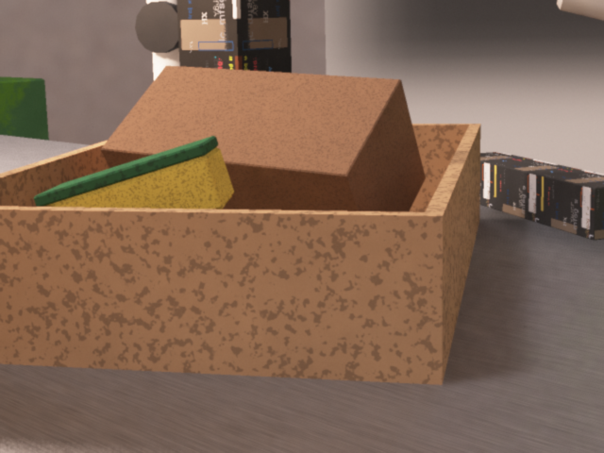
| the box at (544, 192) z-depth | 795 mm. |
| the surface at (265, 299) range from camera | 471 mm. |
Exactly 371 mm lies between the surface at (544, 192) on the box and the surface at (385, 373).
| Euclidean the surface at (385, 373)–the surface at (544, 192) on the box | 371 mm. |
